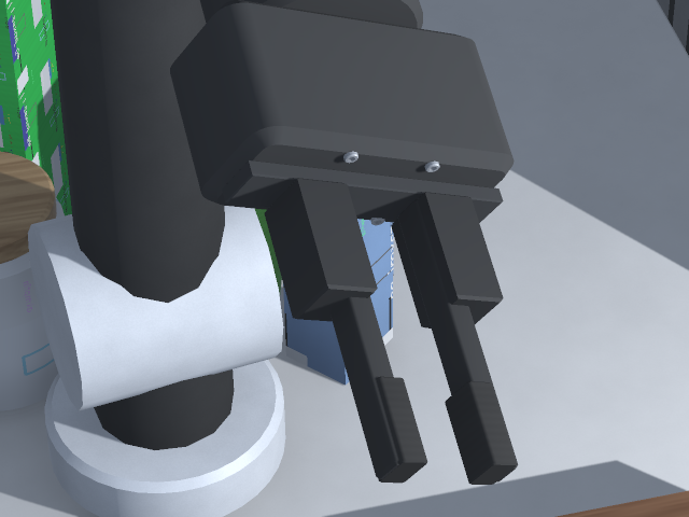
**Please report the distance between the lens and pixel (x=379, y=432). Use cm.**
75.8 cm

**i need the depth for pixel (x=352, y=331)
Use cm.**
77.4 cm

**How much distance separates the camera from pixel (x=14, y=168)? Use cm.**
124.4 cm

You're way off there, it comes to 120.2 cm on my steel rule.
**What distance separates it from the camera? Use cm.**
120.2 cm

